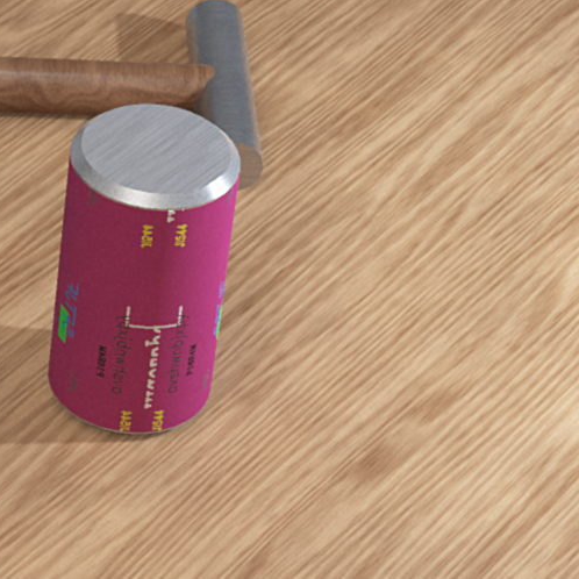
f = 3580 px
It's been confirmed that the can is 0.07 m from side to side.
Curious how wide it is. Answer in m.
0.07 m.
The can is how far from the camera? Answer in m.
1.49 m.
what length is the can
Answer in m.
0.14 m.
